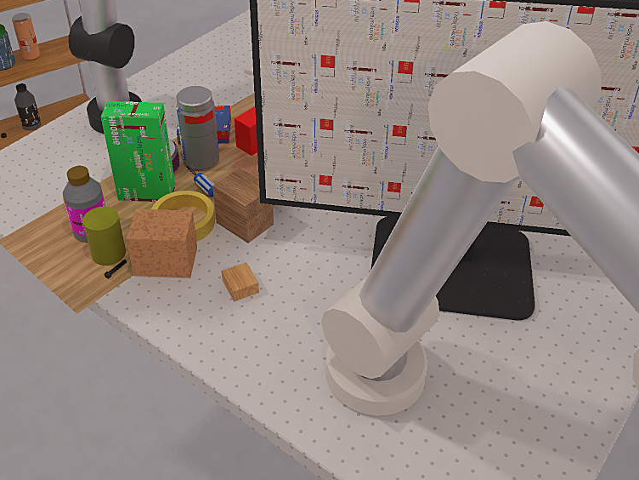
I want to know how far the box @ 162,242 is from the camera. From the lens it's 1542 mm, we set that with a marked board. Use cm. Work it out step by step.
Distance = 154.2 cm (as stated)
There's nothing to calculate: the depth is 154.2 cm.
